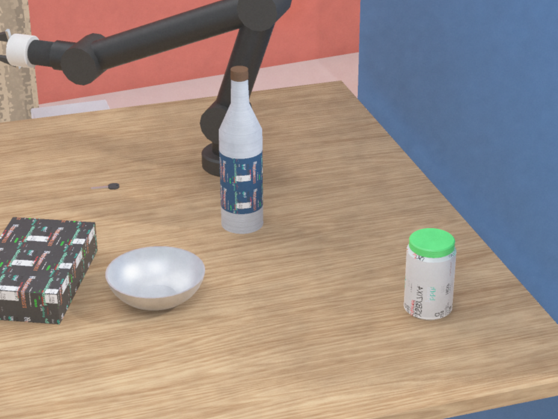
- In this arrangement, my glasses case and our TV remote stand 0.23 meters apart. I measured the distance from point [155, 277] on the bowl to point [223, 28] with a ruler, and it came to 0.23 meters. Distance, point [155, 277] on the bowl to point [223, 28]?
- 0.23 meters
